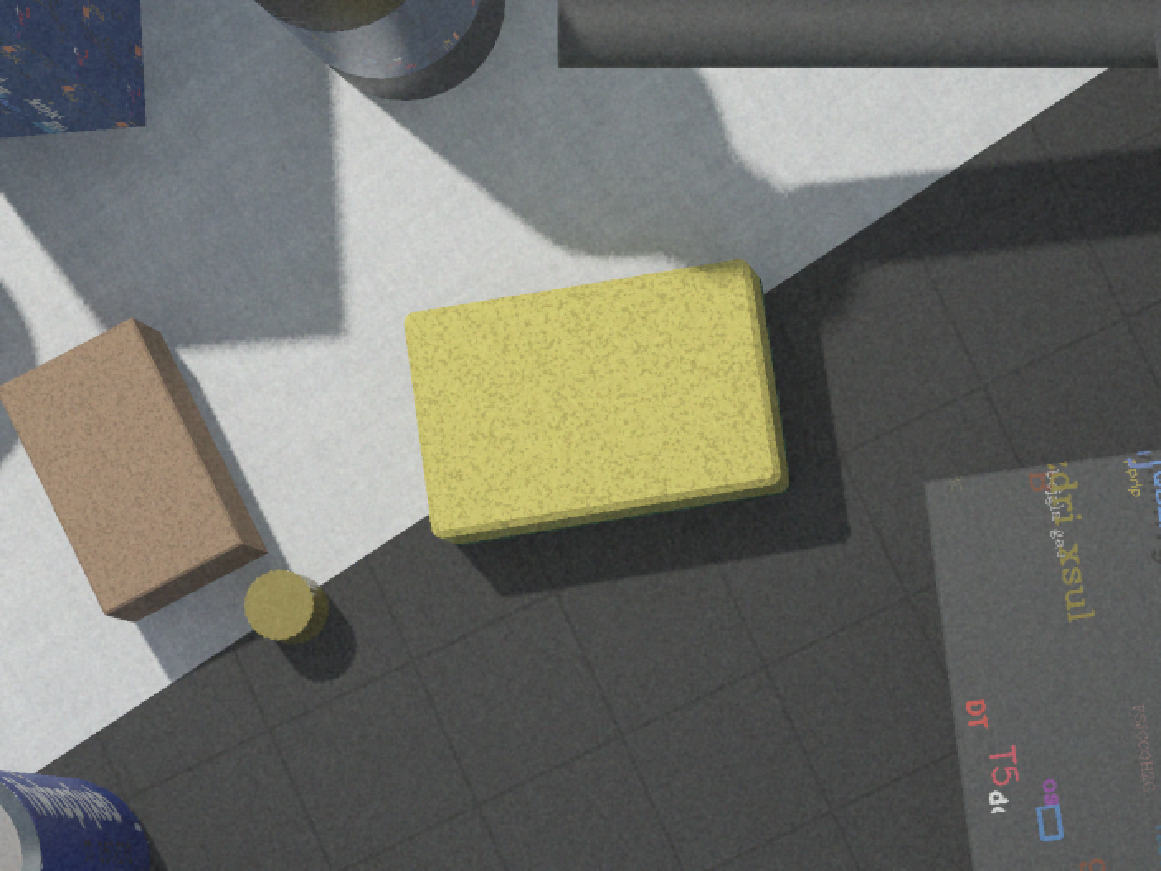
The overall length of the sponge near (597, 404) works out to 0.11 m.
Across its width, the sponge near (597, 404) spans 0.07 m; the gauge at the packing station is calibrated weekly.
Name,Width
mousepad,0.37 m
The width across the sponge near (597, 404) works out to 0.07 m.
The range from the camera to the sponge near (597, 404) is 1.41 m.
